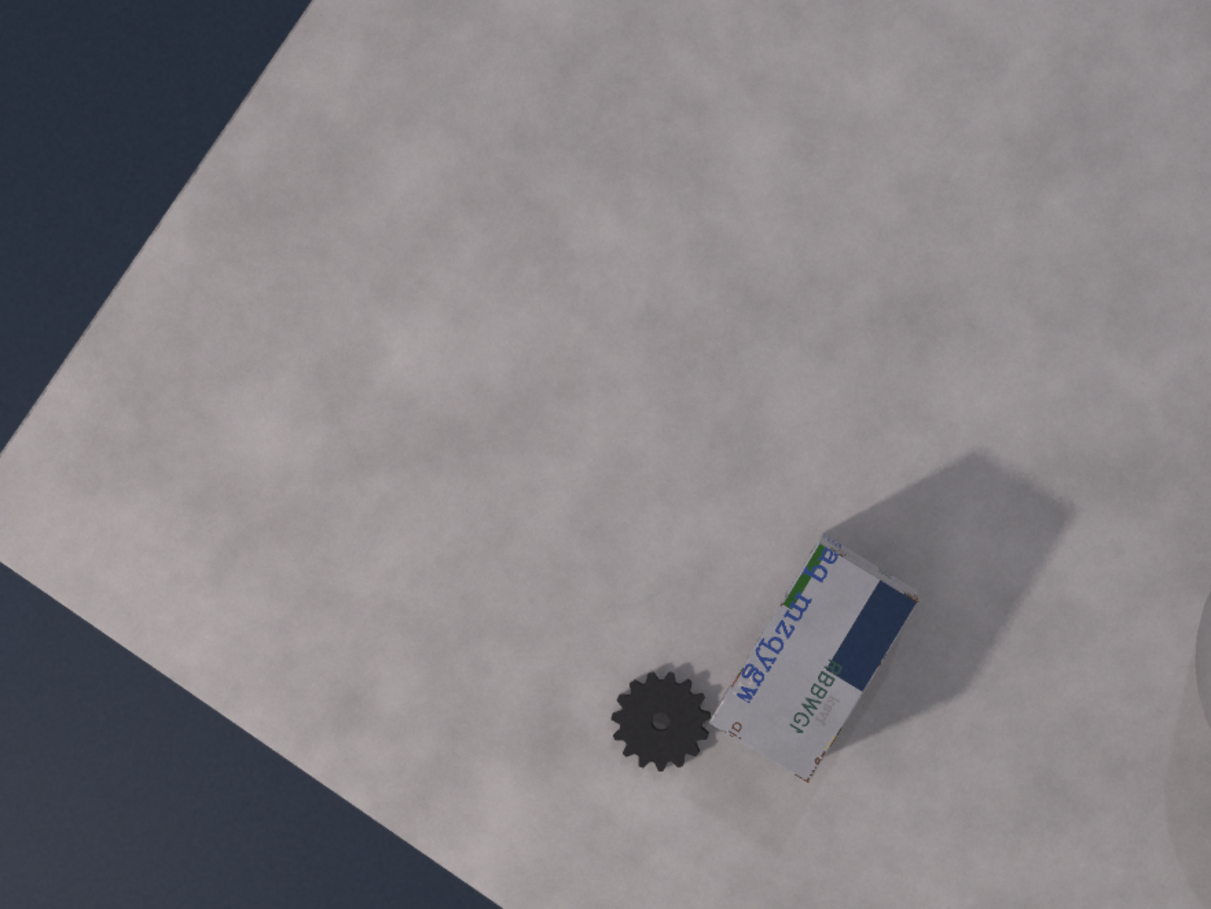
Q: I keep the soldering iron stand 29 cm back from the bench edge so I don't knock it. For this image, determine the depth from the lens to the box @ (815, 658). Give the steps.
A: Physical span ≈ 12.1 cm
Opposite edges: (758, 751), (872, 564)
Span in pixels = √((872 - 758)² + (751 - 564)²) = 219 px
Focal length ≈ 2620 px
Depth = focal length · physical span / span in pixels = 2620 · 12.1 / 219 = 144.8 cm
